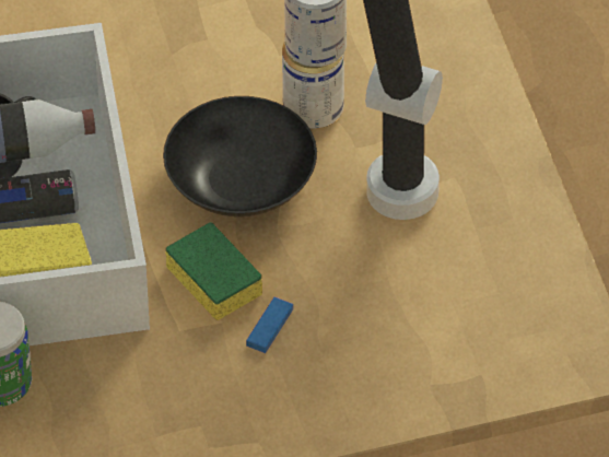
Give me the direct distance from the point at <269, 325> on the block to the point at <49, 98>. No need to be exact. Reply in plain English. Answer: Roughly 45 centimetres in a straight line.
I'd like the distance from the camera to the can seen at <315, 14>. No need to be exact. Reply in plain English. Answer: 520 centimetres or so.
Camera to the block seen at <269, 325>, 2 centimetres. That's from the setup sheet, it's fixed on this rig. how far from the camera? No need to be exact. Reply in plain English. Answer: Roughly 515 centimetres. The 2 centimetres figure must have the wrong number or unit.
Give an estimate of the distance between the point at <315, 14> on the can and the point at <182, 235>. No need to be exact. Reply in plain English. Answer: Just about 31 centimetres.
